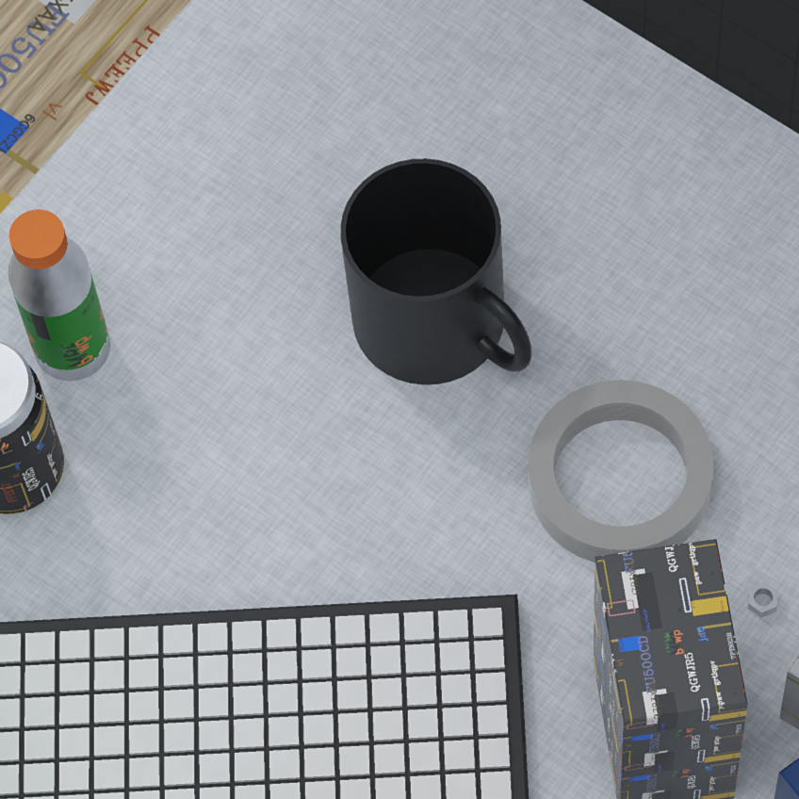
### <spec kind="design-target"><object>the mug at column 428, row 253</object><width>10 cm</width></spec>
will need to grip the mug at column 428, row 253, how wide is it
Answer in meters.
0.09 m.

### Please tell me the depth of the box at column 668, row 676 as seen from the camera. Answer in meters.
1.68 m.

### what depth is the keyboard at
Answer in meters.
1.82 m.

